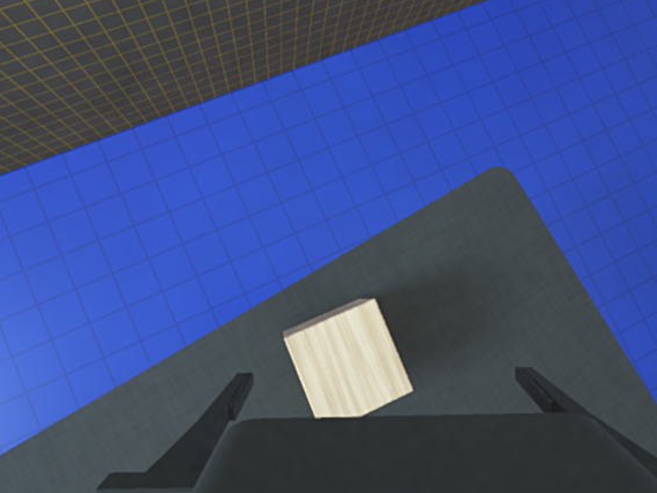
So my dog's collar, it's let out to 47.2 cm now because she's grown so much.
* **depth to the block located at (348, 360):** 21 cm
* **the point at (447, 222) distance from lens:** 27.4 cm
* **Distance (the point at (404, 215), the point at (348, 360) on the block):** 10.3 cm
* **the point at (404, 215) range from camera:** 27.2 cm
